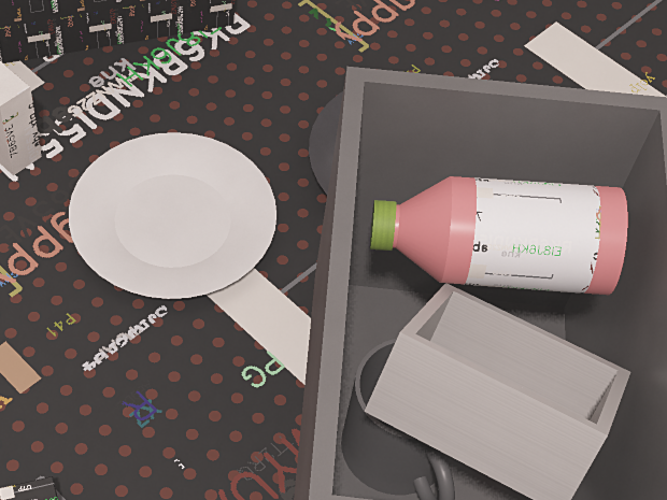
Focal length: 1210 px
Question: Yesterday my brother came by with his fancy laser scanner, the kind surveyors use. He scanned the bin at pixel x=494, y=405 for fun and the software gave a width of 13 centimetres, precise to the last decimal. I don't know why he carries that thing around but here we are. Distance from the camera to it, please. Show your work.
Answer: Actual size = 13.0 cm (given)
Endpoints: (396, 343), (601, 445)
Size in the image = √((601 - 396)² + (445 - 343)²) = 229 px
Distance from the camera = focal length × actual size / size in the image = 1210 × 13.0 / 229 = 68.7 cm
